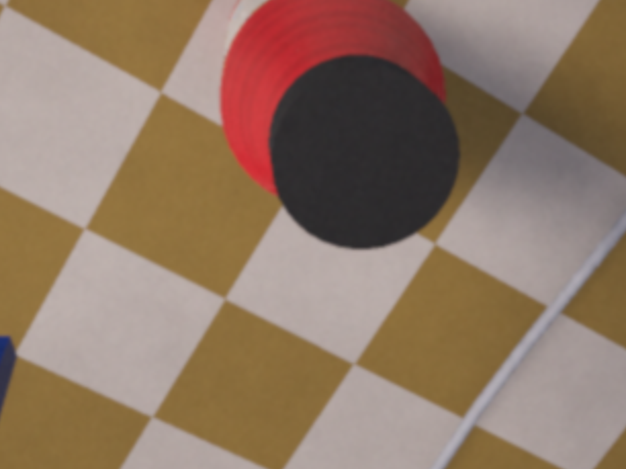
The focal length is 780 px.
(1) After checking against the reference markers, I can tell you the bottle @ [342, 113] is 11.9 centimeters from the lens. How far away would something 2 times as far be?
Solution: 23.8 centimeters
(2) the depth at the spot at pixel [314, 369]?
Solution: ~30.5 centimeters
